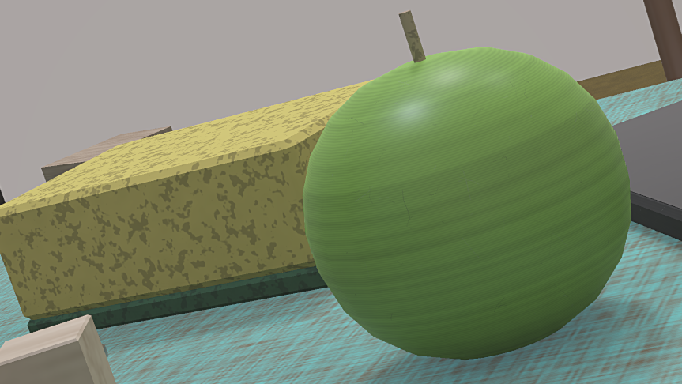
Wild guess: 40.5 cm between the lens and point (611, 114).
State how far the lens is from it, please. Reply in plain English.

Roughly 55.2 cm.

